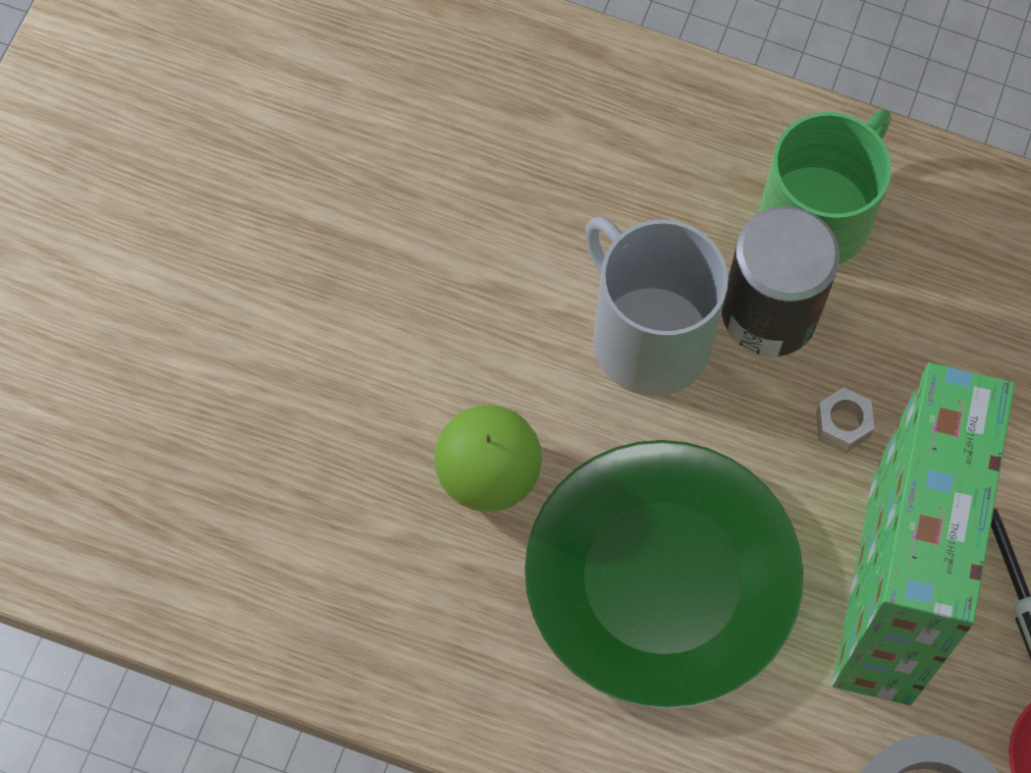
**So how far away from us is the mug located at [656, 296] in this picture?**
Looks like 1.62 meters.

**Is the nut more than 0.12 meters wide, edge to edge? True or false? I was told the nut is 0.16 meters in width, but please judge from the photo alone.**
False.

